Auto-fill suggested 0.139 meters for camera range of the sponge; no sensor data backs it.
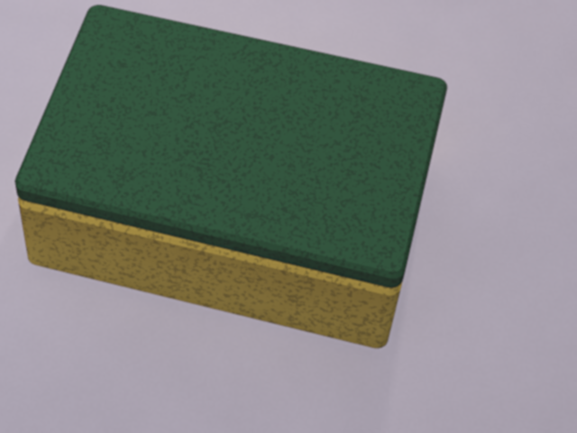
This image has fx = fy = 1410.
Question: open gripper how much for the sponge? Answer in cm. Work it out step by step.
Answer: Distance from the camera ~ 31.4 cm
Opposite edges: (37, 127), (417, 215)
Apparent size = sqrt((417 - 37)**2 + (215 - 127)**2) = 390 px
Actual size = distance from the camera * apparent size / focal length = 31.4 * 390 / 1410 = 8.7 cm
